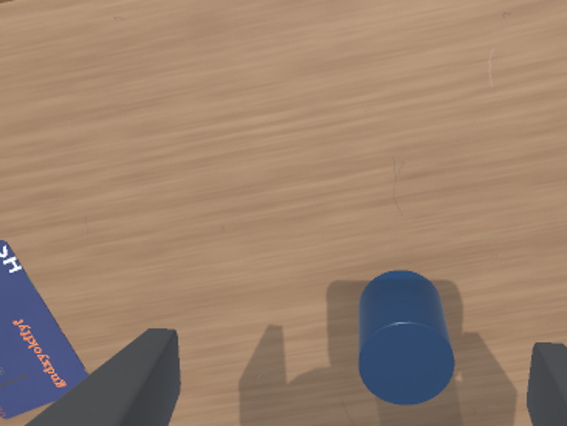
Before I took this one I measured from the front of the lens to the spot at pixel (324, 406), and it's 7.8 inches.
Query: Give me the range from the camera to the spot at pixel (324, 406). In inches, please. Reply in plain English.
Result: It's 7.8 inches away.
